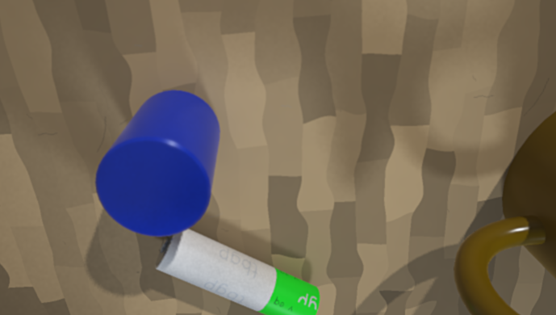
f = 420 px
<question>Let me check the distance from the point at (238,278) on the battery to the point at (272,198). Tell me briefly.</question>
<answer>3.3 centimetres or so.</answer>
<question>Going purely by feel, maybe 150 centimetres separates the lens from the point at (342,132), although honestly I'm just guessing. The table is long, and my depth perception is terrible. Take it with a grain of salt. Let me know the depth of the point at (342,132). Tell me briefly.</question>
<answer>Estimated at 15.3 centimetres.</answer>
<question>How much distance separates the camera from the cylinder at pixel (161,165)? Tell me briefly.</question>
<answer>About 10.6 centimetres from the camera.</answer>
